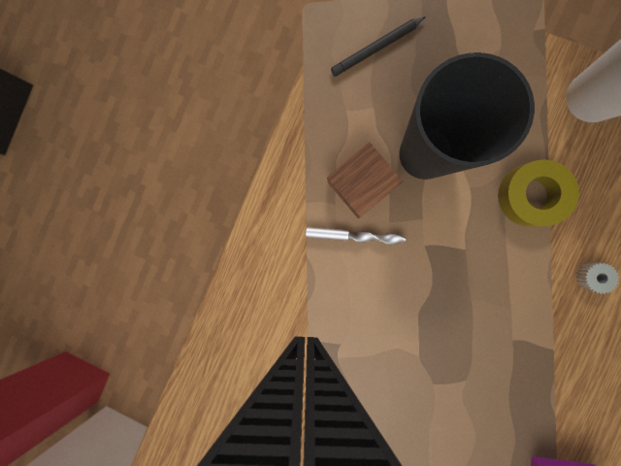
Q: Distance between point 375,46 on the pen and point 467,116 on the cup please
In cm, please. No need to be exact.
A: around 12 centimeters
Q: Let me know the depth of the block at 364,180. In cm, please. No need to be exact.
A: around 29 centimeters
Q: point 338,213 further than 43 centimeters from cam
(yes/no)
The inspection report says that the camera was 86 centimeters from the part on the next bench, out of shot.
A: no
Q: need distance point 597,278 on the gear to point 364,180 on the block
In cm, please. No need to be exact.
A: around 26 centimeters
